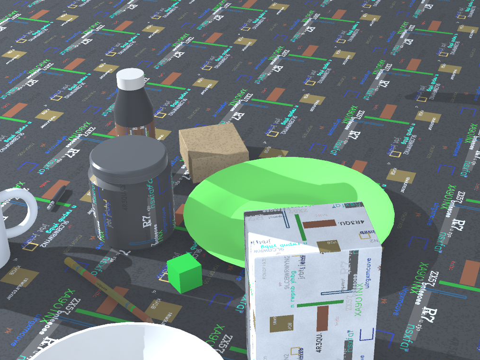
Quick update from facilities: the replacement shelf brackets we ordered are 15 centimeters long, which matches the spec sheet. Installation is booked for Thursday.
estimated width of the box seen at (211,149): 7.3 centimeters
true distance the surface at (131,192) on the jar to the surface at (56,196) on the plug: 16 centimeters
